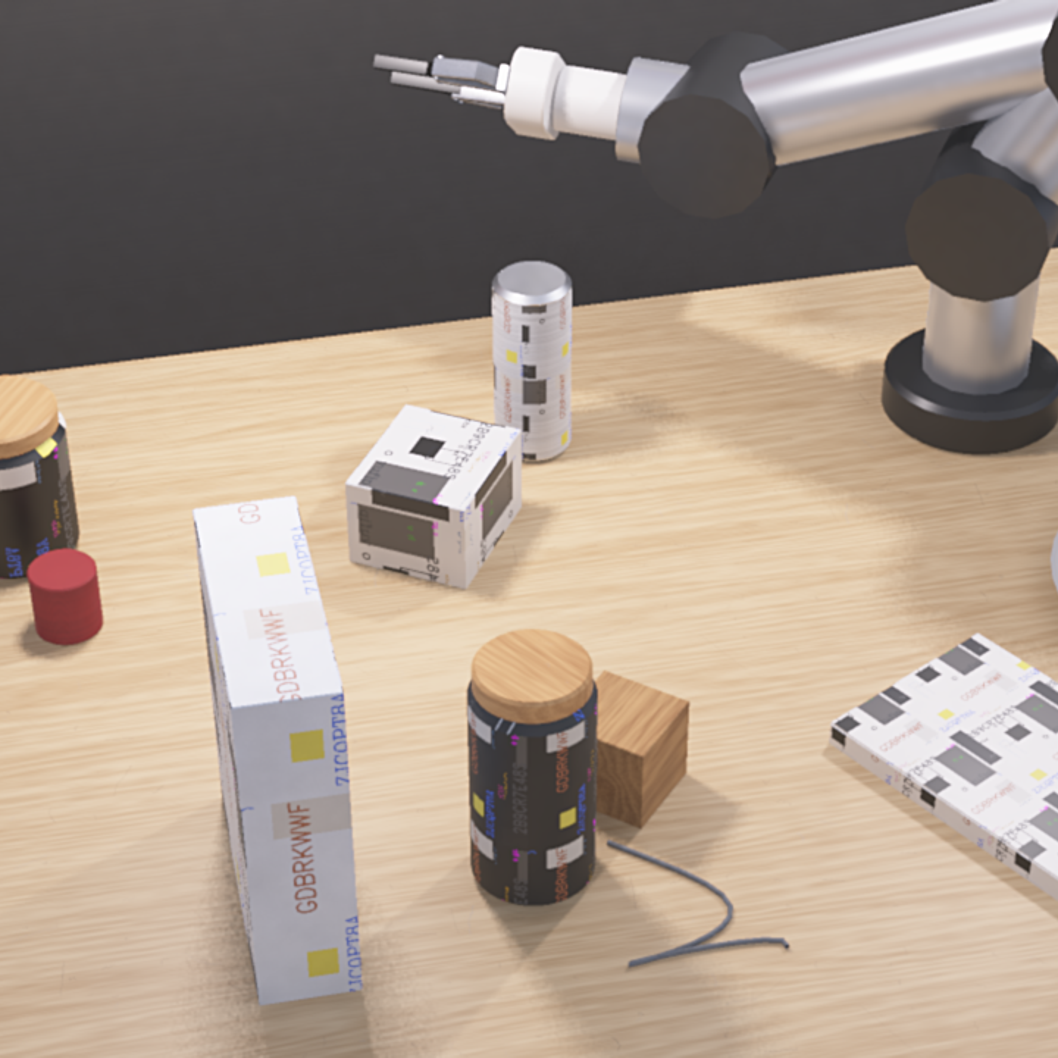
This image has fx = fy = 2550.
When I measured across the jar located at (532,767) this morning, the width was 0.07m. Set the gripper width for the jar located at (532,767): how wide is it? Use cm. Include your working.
Real size = 7.0 cm (from the question)
No estimate is needed, so the answer is 7.0 cm.
